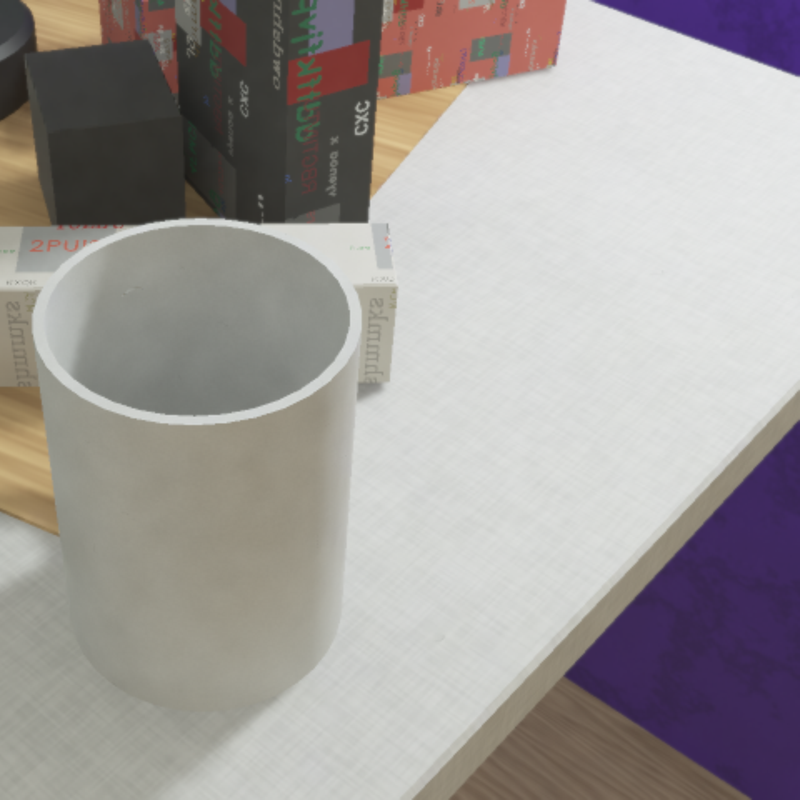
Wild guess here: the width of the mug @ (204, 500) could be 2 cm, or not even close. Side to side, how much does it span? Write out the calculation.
Distance from the camera ≈ 36.4 cm
Edge pixels: (50, 465), (350, 465)
Span in the image = 350 - 50 = 300 px
Focal length ≈ 1400 px
Actual span = distance from the camera · span in the image / focal length = 36.4 · 300 / 1400 = 7.8 cm
